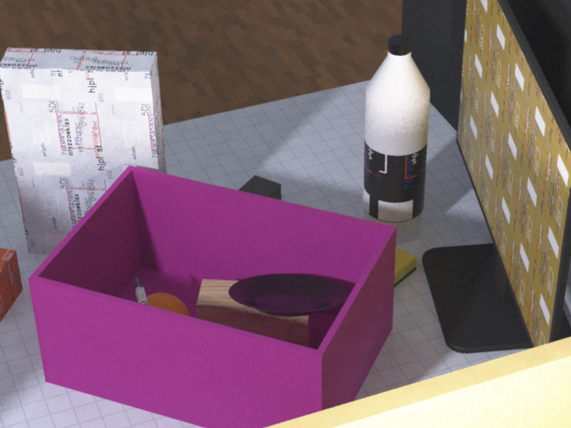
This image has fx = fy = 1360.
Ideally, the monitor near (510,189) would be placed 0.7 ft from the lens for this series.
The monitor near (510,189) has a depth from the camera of 5.6 ft.
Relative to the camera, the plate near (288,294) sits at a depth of 5.7 ft.
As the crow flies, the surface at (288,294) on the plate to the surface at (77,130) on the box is 1.2 ft.
